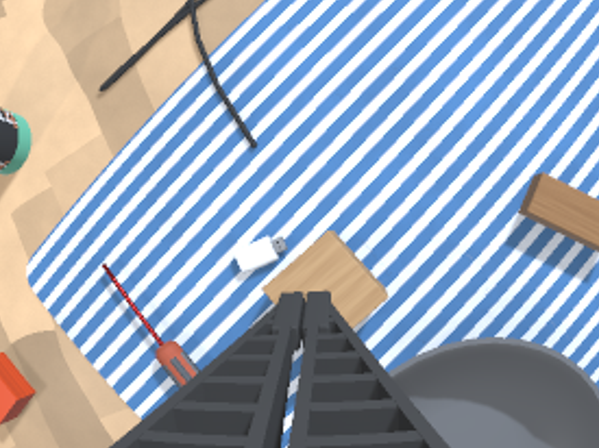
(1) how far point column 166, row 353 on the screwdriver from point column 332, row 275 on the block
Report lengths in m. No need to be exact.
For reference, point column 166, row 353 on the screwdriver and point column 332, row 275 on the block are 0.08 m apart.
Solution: The direct distance between point column 166, row 353 on the screwdriver and point column 332, row 275 on the block works out to 0.08 m.
